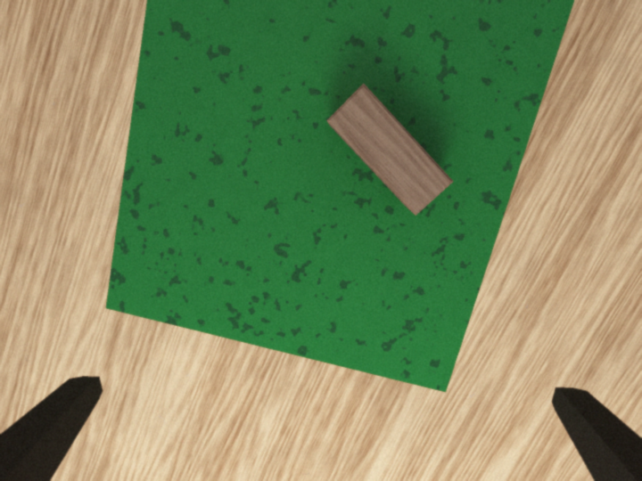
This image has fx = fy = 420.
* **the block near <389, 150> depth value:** 23.2cm
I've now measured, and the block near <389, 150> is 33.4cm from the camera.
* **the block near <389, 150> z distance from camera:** 33.4cm
